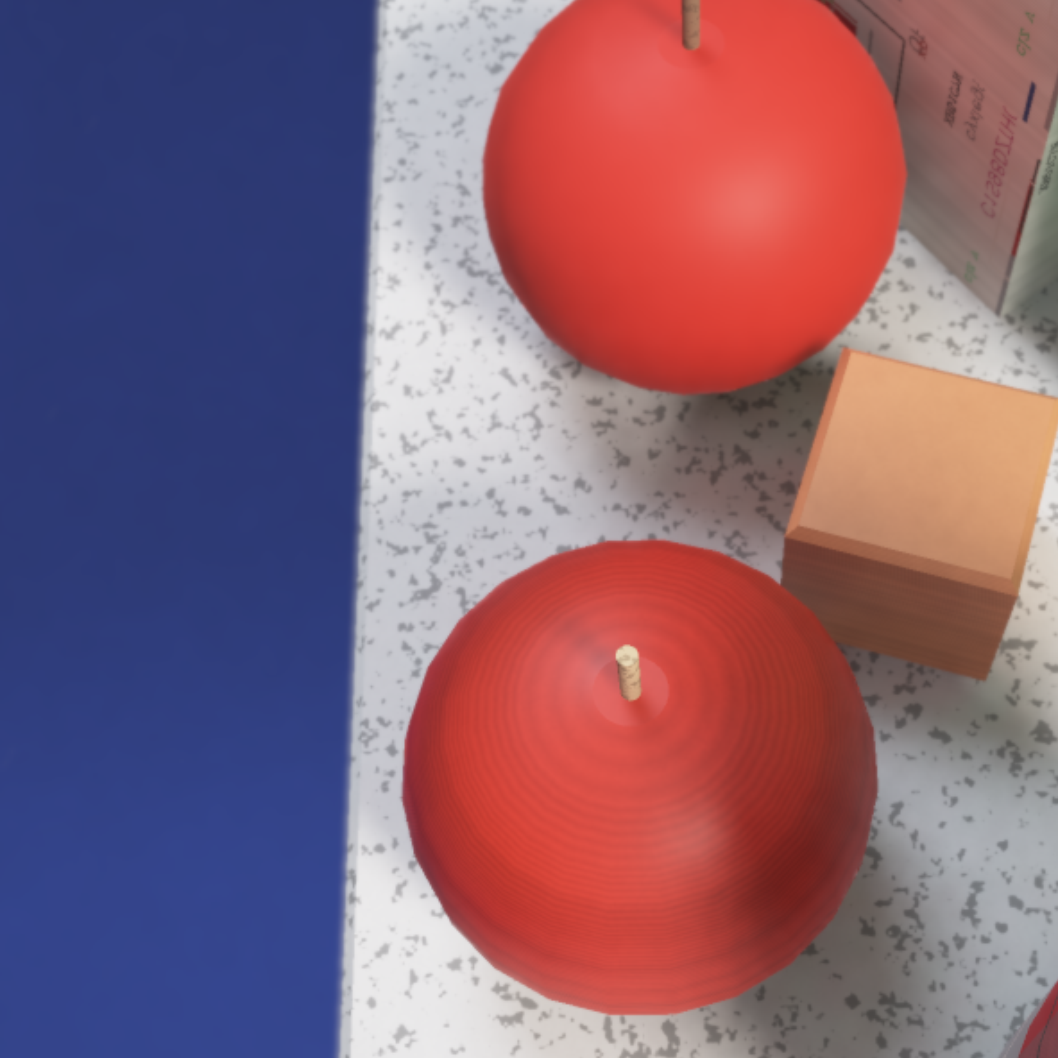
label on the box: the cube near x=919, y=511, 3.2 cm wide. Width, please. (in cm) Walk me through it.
True size ≈ 3.2 cm (as stated)
Answer: 3.2 cm
